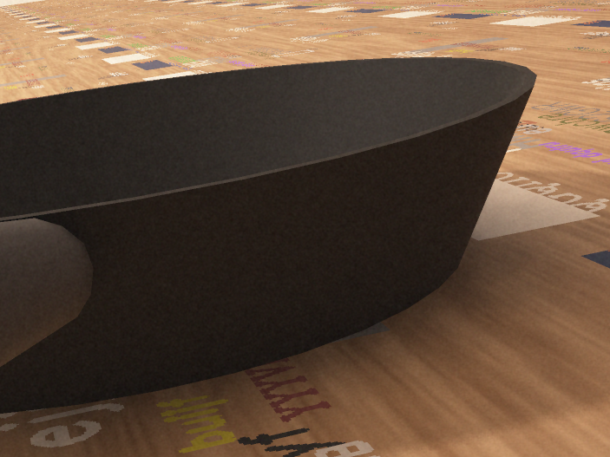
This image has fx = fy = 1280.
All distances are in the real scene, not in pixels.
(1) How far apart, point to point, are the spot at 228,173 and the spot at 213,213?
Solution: Just about 20.5 centimetres.
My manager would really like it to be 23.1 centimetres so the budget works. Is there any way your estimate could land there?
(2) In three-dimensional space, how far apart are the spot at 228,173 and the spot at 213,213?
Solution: About 20.5 centimetres.
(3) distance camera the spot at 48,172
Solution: Close to 44.9 centimetres.
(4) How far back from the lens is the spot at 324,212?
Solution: Somewhere near 25.6 centimetres.
